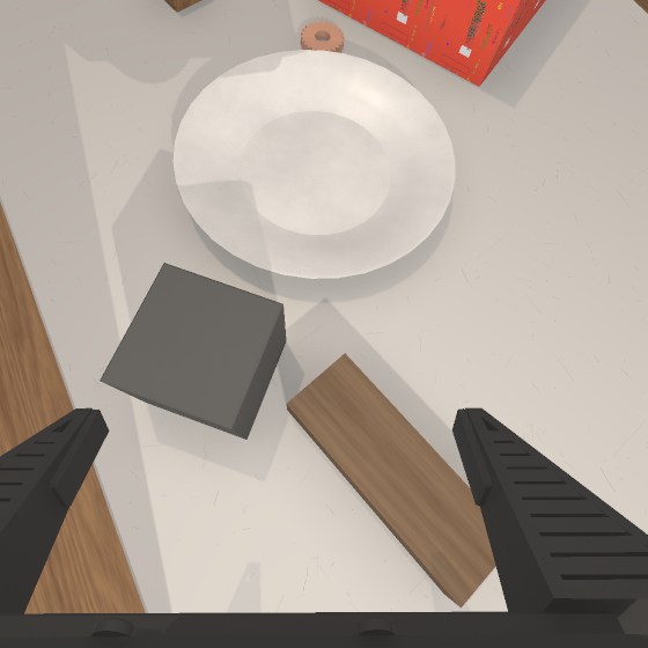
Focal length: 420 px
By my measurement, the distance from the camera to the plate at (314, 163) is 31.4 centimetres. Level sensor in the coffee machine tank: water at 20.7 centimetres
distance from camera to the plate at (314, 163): 31.4 centimetres.
